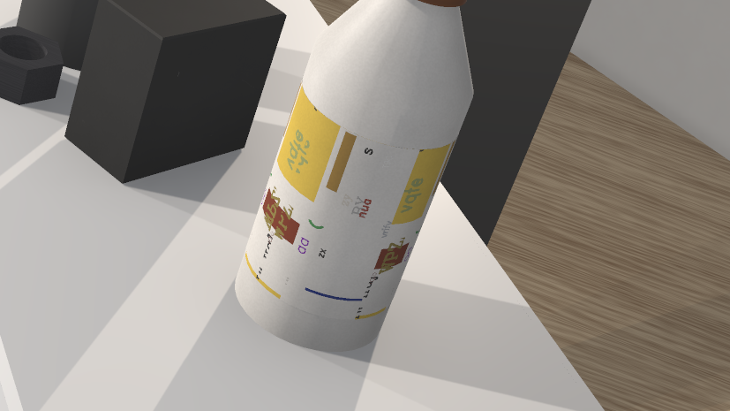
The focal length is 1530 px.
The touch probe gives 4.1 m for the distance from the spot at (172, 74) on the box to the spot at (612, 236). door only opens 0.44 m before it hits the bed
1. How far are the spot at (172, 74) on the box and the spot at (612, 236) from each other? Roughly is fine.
4.1 m
